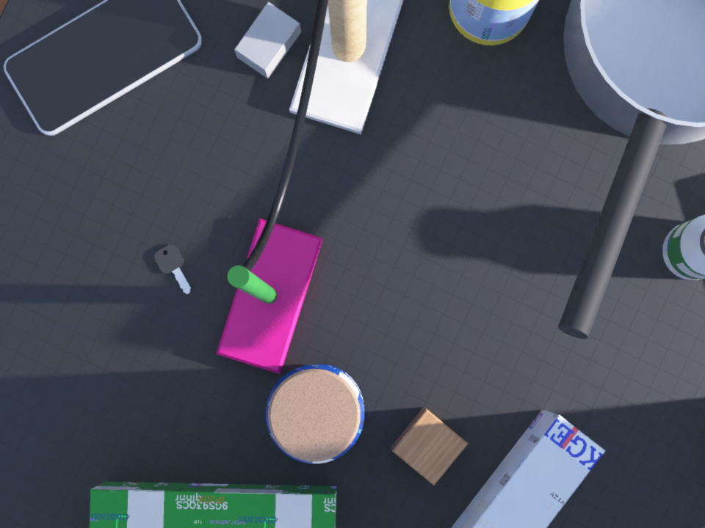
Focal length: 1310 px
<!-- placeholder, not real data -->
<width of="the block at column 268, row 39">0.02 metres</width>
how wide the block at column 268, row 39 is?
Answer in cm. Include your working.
Depth ≈ 100.4 cm
Opposite edges: (249, 27), (285, 52)
Apparent size = √((285 − 249)² + (52 − 27)²) = 44 px
Physical size = depth × apparent size ÷ focal length = 100.4 × 44 ÷ 1310 = 3.4 cm
